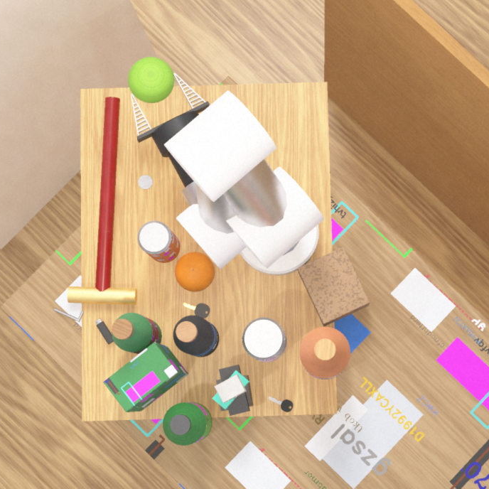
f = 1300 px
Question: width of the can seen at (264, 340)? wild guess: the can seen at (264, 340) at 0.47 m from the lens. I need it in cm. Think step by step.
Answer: Distance from the camera: about 199.7 cm
Edges: (248, 324), (280, 355)
Size in the image = sqrt((280 - 248)^2 + (355 - 324)^2) = 45 px
Actual size = distance from the camera * size in the image / focal length = 199.7 * 45 / 1300 = 6.9 cm
